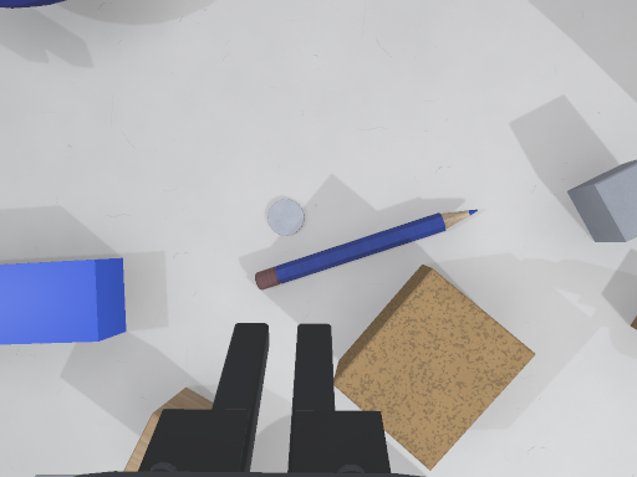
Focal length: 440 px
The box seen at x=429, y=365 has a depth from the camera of 0.203 metres.
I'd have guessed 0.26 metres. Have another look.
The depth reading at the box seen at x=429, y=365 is 0.203 metres.
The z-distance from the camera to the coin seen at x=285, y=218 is 0.253 metres.
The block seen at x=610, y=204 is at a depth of 0.206 metres.
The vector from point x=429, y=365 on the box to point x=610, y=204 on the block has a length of 0.113 metres.
